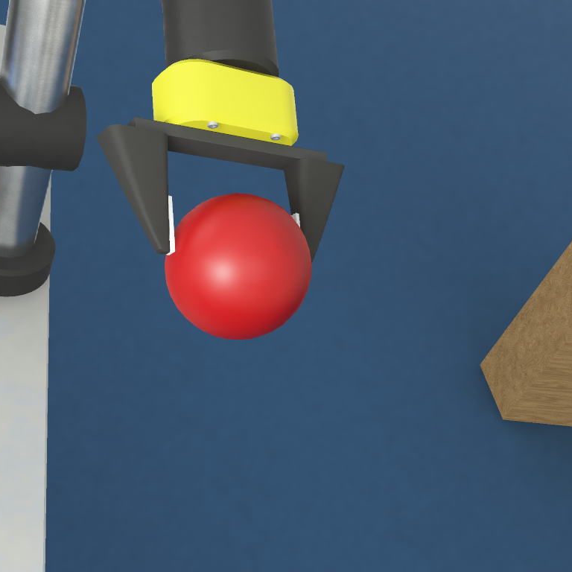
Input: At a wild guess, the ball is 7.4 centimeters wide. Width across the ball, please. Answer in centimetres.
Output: 6.1
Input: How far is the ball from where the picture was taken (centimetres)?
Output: 37.8
